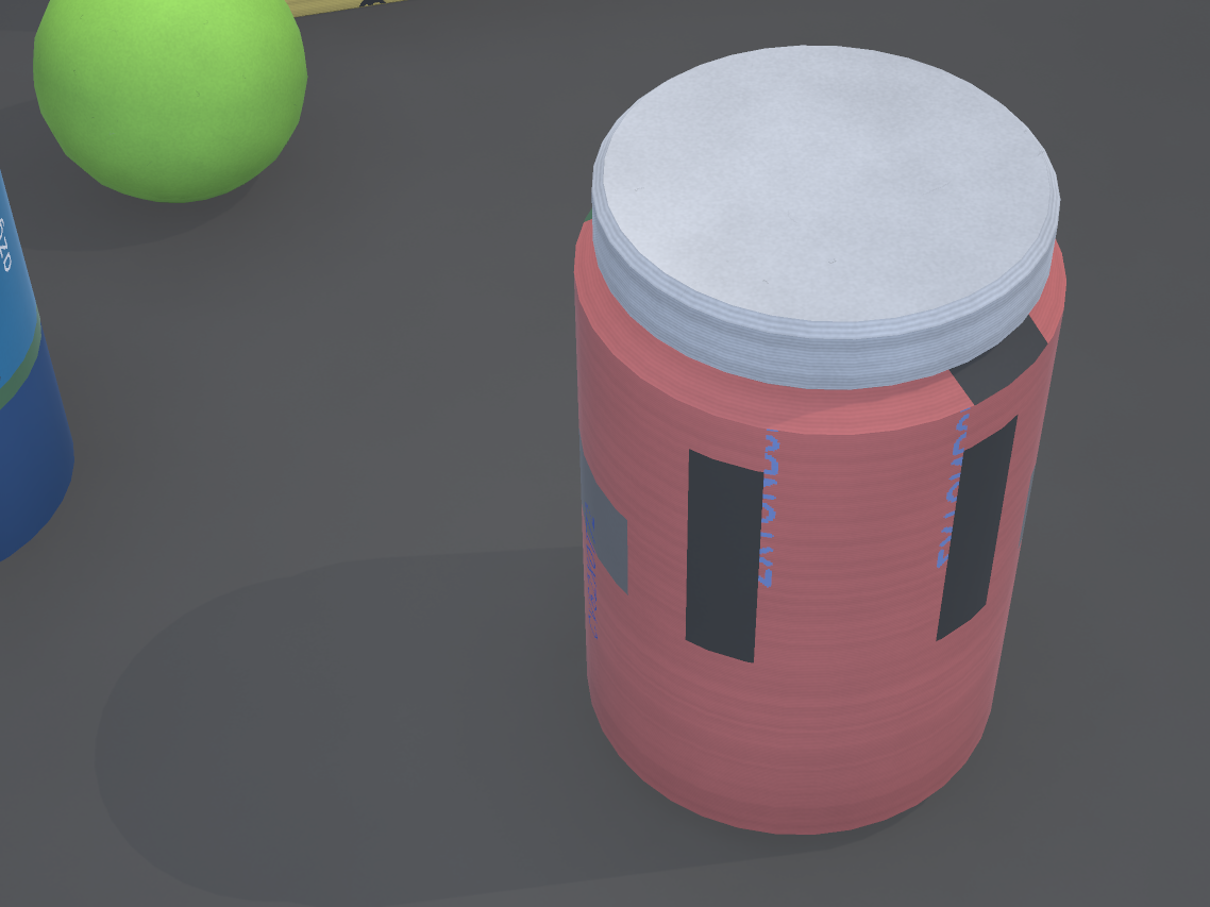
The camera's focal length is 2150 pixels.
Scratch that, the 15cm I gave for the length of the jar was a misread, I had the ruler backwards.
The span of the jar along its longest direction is 16cm.
